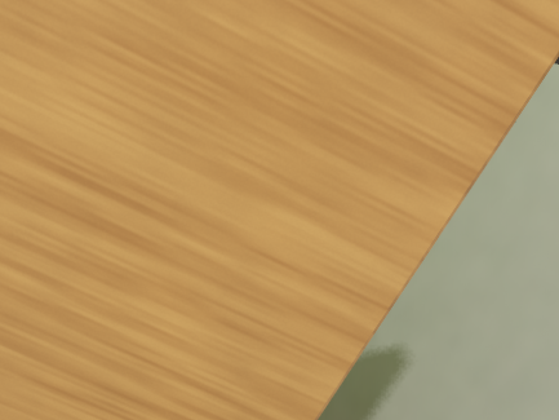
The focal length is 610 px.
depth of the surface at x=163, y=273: 22 cm
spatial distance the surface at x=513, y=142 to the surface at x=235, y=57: 53 cm
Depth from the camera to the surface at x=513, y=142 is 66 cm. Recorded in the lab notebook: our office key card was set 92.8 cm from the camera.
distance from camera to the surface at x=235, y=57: 19.7 cm
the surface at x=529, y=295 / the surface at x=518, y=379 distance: 7.3 cm
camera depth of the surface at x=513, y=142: 66 cm
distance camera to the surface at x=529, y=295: 51.8 cm
